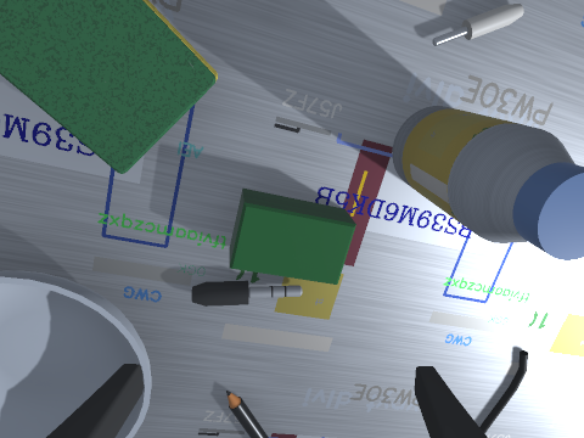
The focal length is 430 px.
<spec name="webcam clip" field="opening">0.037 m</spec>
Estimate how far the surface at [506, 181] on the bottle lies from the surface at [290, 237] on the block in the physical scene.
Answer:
approx. 0.103 m
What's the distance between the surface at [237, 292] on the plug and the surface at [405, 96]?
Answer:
approx. 0.136 m
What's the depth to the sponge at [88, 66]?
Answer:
approx. 0.164 m
